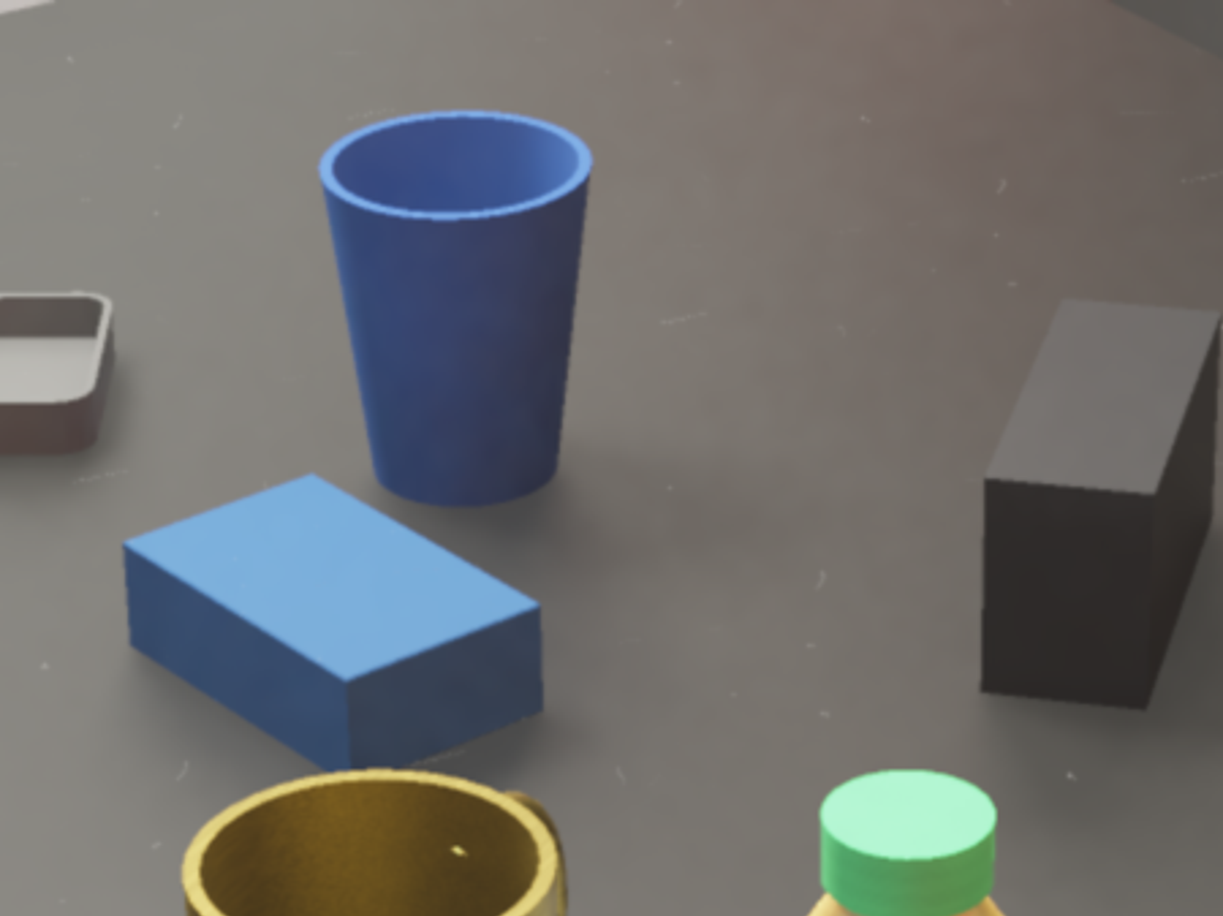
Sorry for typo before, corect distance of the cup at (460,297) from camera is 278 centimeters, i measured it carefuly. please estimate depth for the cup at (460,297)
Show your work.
Distance = 278.0 cm (given)
No estimate is needed, so the answer is 278.0 cm.
